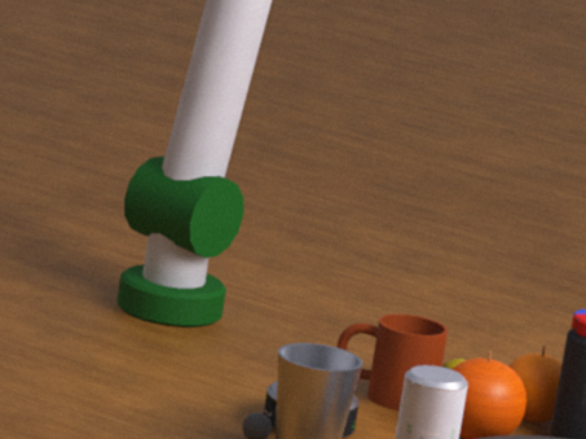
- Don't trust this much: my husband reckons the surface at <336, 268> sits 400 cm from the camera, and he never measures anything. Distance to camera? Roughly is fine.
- 338 cm
